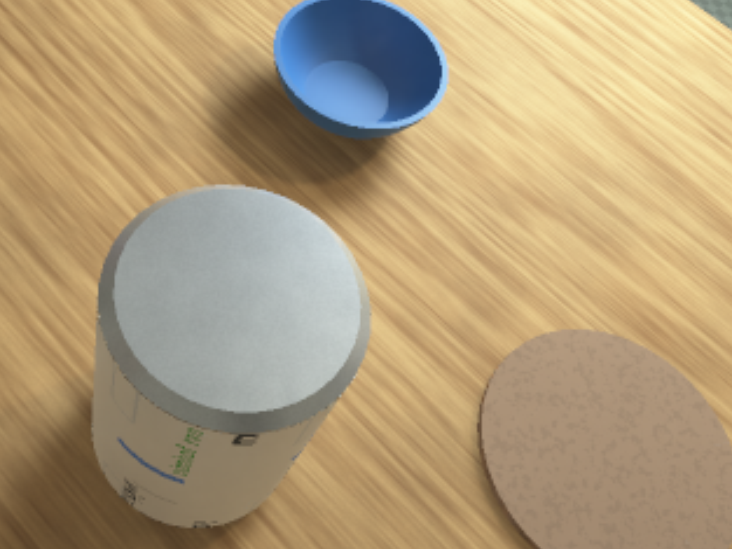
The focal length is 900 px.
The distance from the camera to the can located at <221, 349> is 23 cm.
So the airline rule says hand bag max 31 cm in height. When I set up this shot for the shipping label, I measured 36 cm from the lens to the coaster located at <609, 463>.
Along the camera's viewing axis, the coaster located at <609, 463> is 36 cm out.
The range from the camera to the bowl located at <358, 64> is 42 cm.
